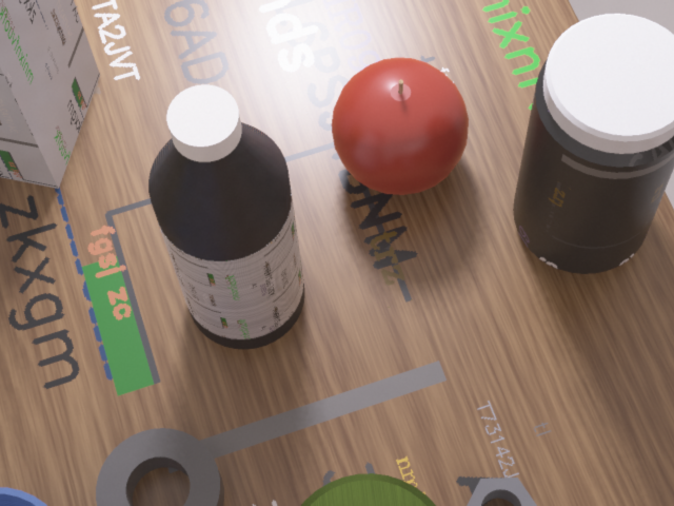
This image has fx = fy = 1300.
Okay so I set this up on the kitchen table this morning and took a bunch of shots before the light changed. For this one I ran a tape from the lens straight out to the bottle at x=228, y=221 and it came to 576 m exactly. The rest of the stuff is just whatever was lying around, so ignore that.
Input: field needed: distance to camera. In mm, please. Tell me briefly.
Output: I think there's been a mix-up: it looks like 576 millimetres, not 576 m.
